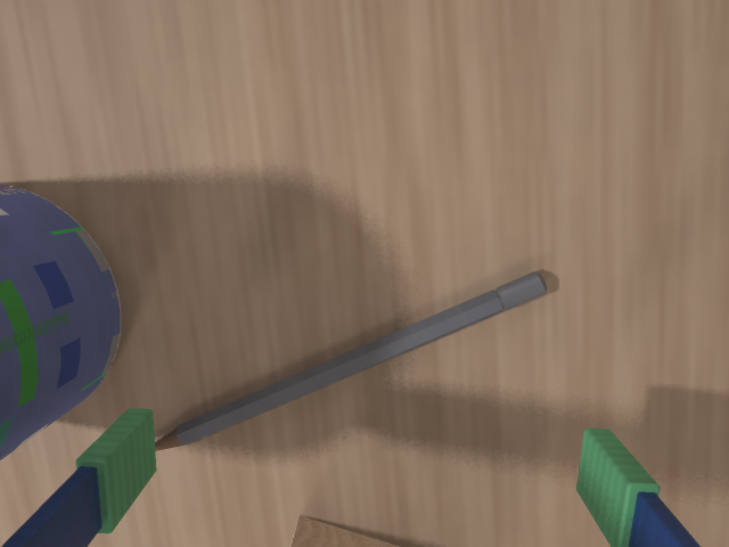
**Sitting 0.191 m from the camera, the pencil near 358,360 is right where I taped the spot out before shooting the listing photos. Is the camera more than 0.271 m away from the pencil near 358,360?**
no

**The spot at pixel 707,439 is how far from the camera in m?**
around 0.198 m

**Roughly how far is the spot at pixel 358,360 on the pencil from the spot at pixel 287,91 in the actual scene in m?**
around 0.102 m

